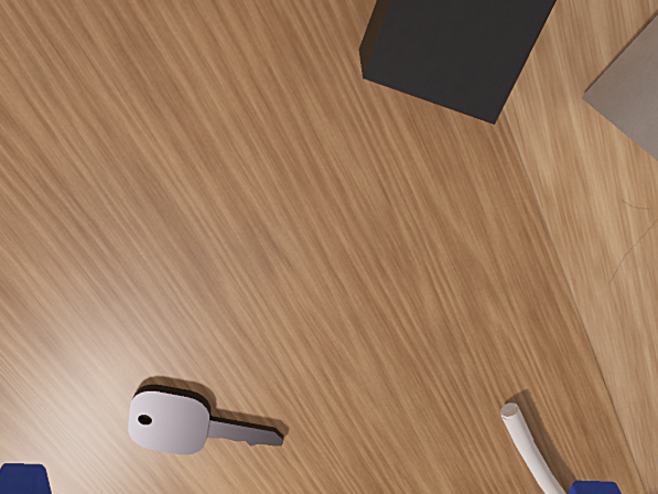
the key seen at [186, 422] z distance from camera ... 175 mm
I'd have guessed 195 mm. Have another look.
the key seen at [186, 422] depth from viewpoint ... 175 mm
